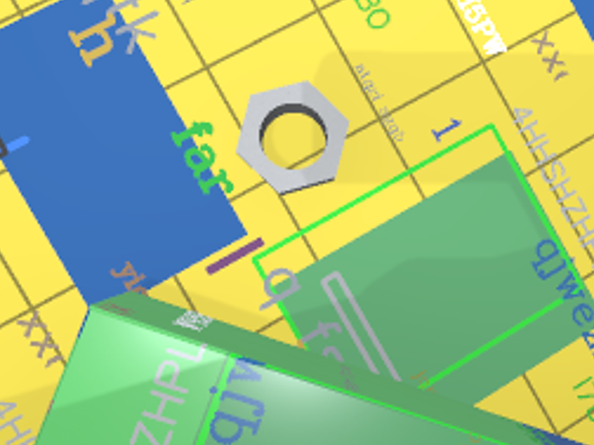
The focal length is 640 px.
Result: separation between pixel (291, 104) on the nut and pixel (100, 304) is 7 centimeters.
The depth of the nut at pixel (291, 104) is 18 centimeters.
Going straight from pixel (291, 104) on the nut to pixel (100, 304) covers 7 centimeters.
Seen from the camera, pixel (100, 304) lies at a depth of 16 centimeters.
